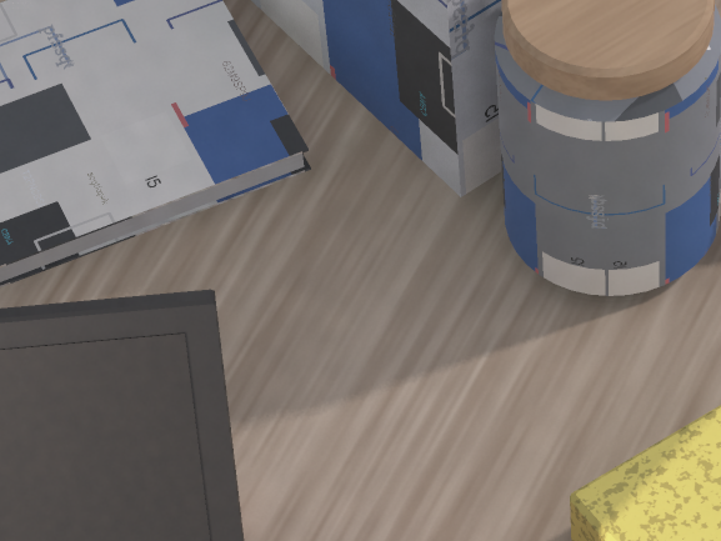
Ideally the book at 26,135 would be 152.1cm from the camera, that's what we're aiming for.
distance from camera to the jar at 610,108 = 115.7cm.
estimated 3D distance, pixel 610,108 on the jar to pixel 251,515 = 17.8cm.
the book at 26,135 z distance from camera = 128.4cm.
